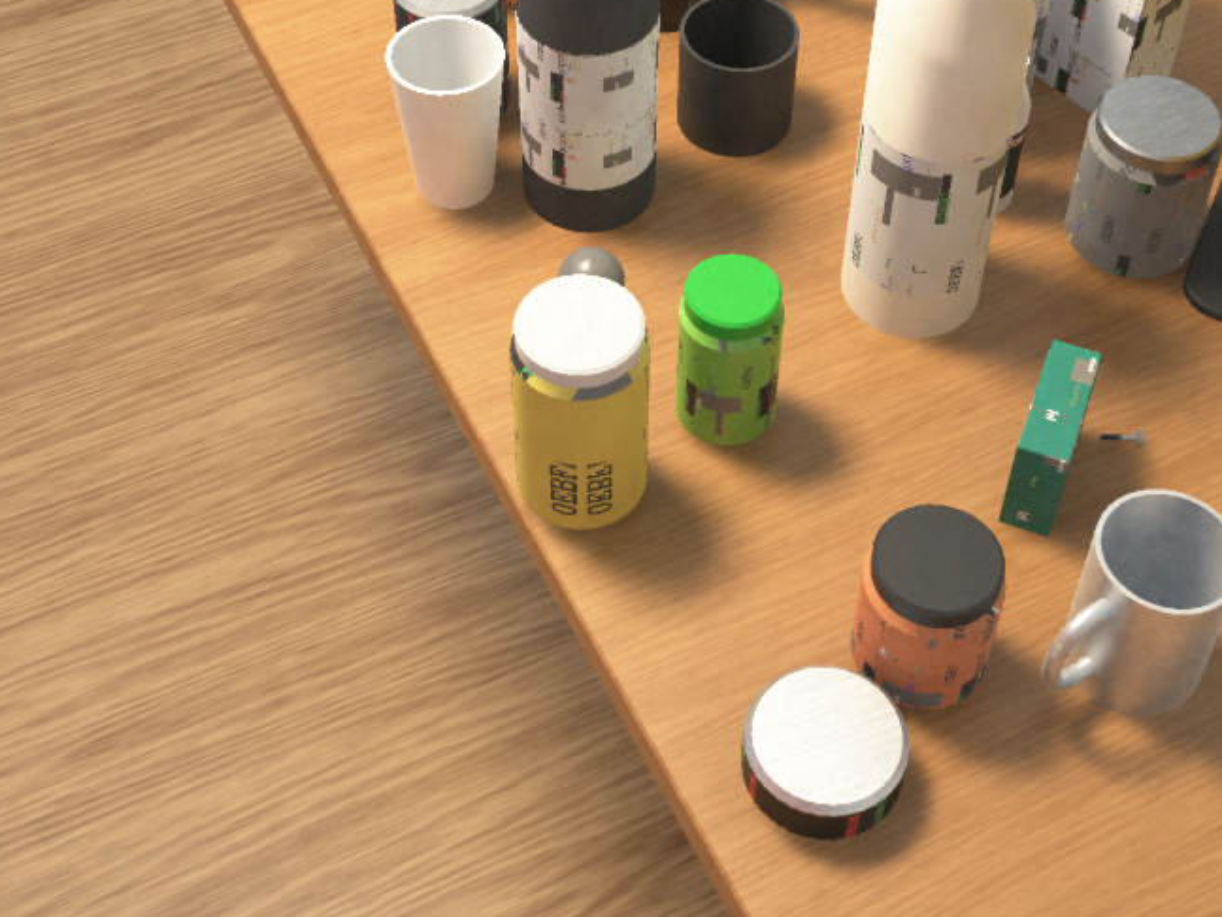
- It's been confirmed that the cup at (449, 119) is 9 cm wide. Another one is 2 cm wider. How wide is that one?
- 11 cm
